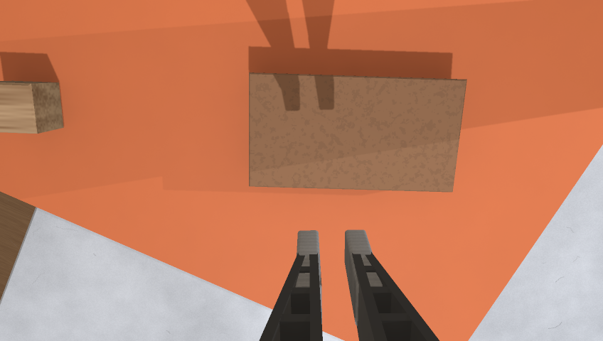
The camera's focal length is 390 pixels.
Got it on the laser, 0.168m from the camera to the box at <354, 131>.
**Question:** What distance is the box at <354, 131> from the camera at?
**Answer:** 0.168m

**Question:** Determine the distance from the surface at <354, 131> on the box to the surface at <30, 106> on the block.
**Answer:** 0.135m

